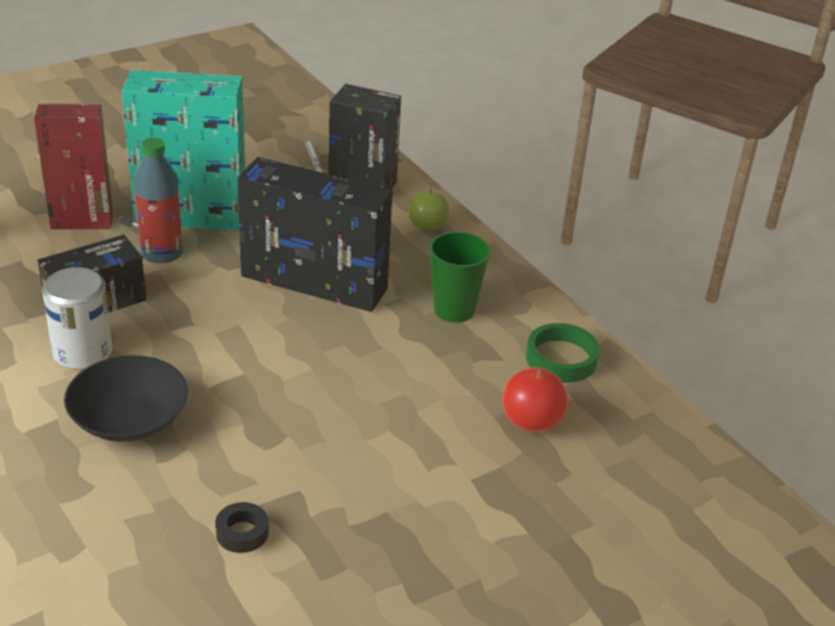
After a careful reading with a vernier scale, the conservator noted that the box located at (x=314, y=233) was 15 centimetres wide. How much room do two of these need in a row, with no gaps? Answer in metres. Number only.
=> 0.3
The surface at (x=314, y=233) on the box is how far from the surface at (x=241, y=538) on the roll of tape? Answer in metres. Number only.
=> 0.34
